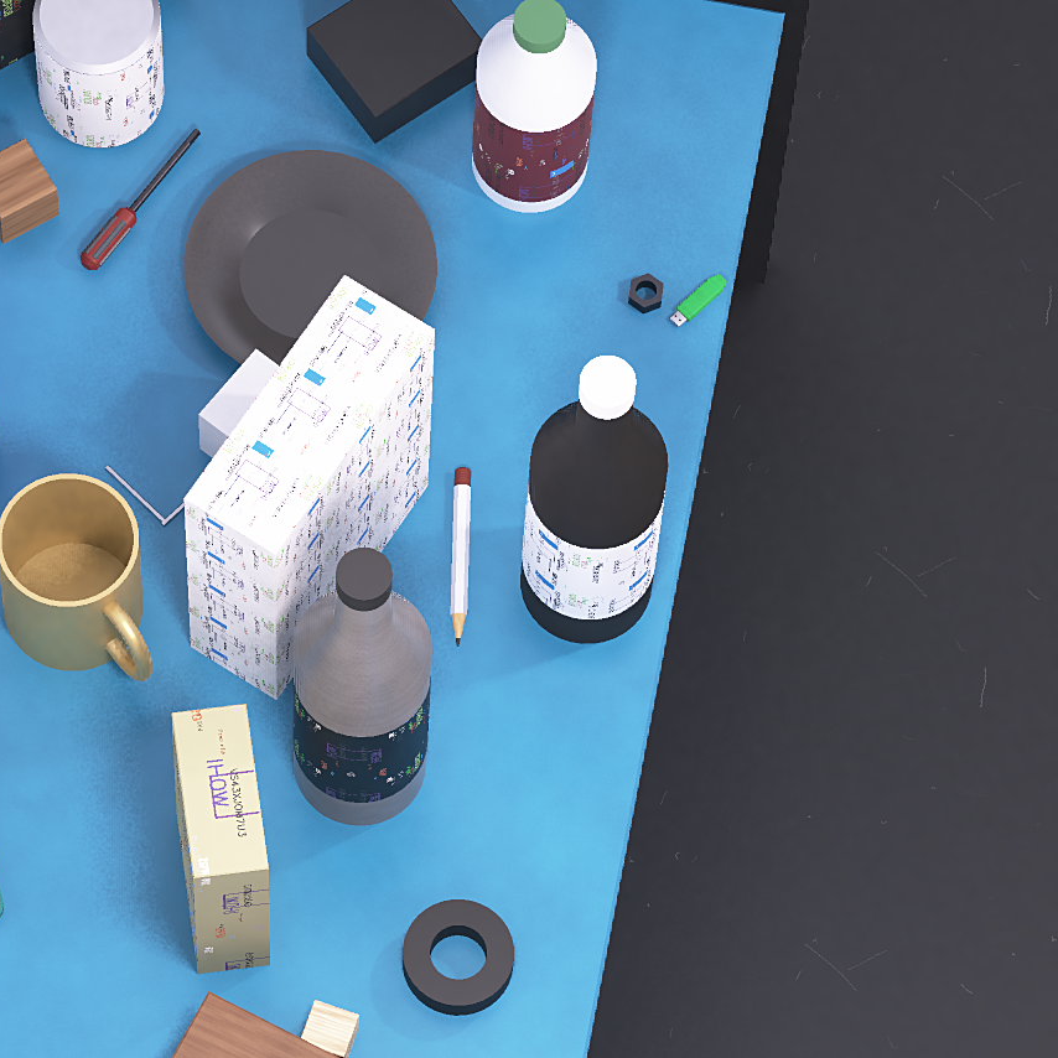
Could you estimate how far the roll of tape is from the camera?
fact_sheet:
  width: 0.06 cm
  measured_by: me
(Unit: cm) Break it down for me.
0.06 cm can't be right, so I'll go by the picture.
Physical span ≈ 6.2 cm
Edge pixels: (403, 957), (513, 957)
Span in pixels = 513 - 403 = 110 px
Focal length ≈ 6790 px
Distance = focal length * physical span / span in pixels = 6790 * 6.2 / 110 = 382.7 cm
